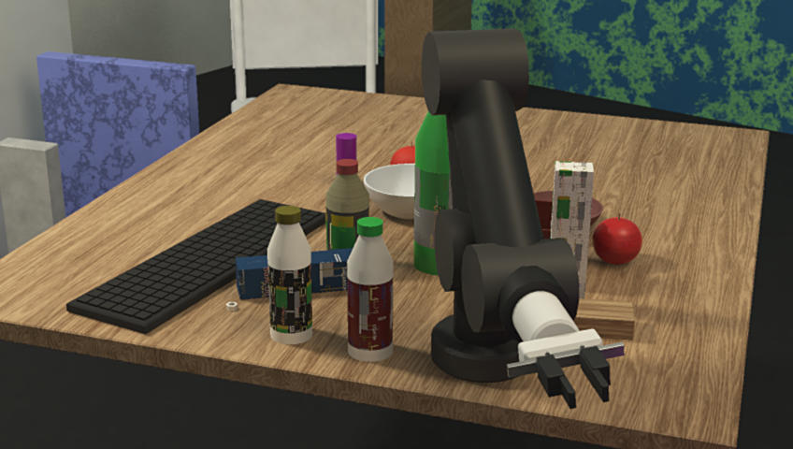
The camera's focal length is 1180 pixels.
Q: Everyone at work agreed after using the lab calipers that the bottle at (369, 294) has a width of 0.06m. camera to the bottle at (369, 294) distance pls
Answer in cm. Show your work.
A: Physical size: about 6.0 cm (as stated)
Opposite edges: (347, 289), (393, 289)
Apparent size = 393 - 347 = 46 px
Distance from the camera = focal length * physical size / apparent size = 1180 * 6.0 / 46 = 153.9 cm
